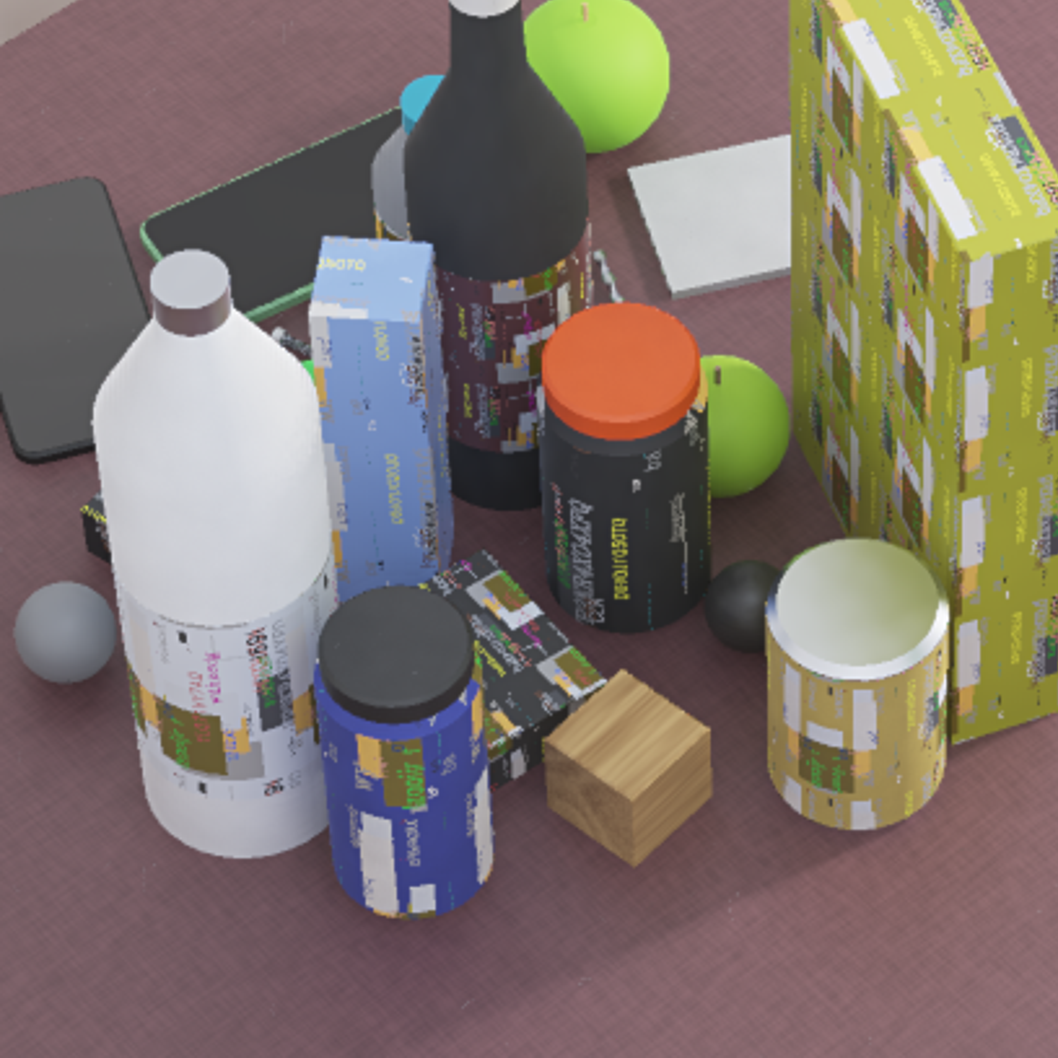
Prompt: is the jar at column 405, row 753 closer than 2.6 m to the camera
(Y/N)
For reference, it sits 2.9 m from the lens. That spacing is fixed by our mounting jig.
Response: N

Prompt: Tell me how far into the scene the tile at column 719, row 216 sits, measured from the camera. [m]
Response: That's 3.3 m.

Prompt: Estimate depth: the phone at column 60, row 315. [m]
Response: The depth is 3.3 m.

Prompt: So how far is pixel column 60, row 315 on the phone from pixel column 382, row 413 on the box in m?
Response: 0.3 m

